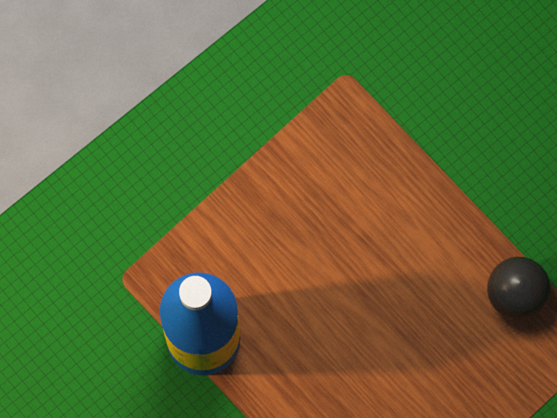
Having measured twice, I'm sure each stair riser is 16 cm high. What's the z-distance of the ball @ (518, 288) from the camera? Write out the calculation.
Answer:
Real span: about 6.3 cm
Edges: (487, 288), (549, 288)
Span in pixels = 549 - 487 = 62 px
Focal length: about 3040 px
Distance from the camera = focal length * real span / span in pixels = 3040 * 6.3 / 62 = 308.9 cm
